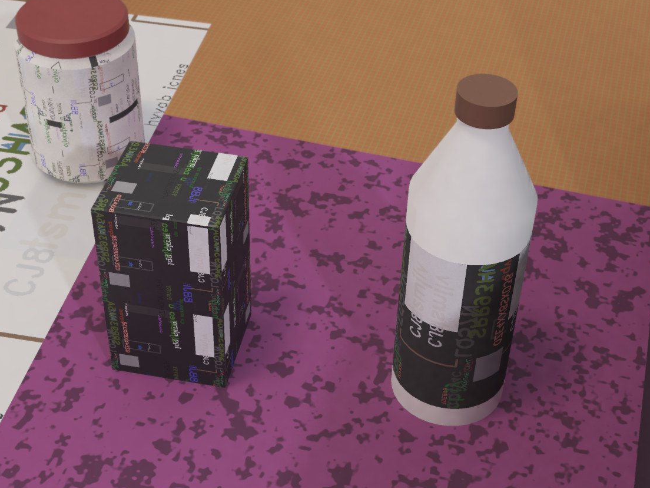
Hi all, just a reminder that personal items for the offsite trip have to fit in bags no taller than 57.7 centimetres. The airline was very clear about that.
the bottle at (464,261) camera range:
58.8 centimetres.
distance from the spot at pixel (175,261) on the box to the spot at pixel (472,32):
189.6 centimetres.
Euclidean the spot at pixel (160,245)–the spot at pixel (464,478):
21.4 centimetres.
